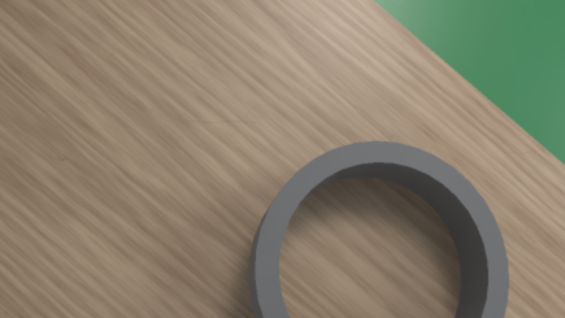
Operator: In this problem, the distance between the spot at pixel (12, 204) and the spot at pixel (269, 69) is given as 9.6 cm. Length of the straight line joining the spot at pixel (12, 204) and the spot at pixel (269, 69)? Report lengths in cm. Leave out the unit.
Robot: 9.6
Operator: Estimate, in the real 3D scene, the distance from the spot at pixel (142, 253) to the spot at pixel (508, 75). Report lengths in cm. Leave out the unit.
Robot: 15.5
